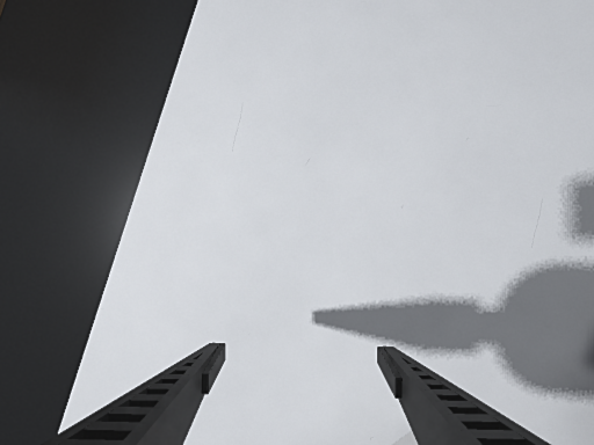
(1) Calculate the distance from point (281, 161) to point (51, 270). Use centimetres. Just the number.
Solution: 115.3
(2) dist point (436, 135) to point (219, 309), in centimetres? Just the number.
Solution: 15.5
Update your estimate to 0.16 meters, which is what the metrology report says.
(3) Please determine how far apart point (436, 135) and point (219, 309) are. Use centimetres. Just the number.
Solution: 16
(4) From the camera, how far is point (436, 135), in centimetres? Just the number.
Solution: 22.6
